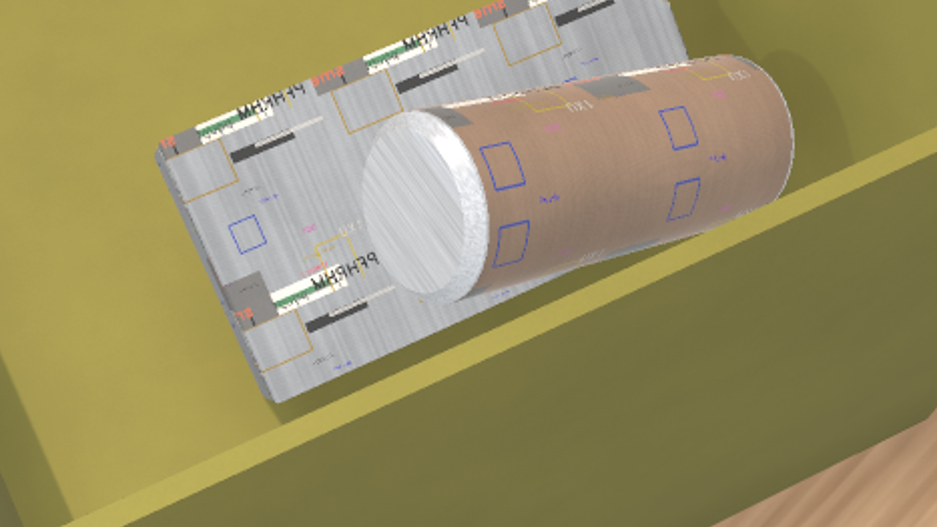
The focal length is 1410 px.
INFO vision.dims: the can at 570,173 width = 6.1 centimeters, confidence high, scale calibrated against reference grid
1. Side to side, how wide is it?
6.1 centimeters
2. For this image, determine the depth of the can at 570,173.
That's 46.3 centimeters.
